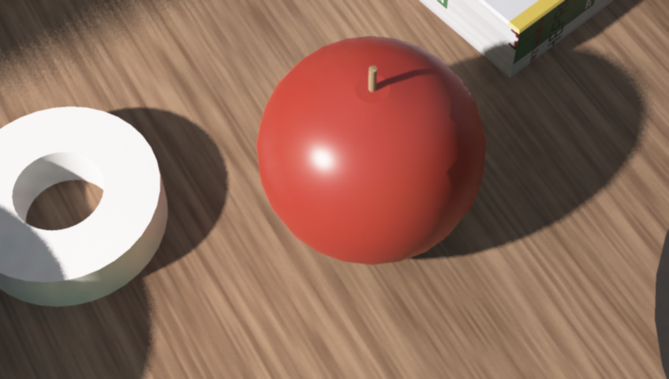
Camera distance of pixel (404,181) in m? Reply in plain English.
About 0.347 meters from the camera.
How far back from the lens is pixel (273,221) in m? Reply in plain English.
Roughly 0.409 meters.
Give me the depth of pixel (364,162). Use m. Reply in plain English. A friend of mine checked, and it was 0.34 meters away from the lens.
The depth is 0.34 meters.
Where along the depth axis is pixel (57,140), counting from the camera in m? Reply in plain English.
The depth is 0.4 meters.
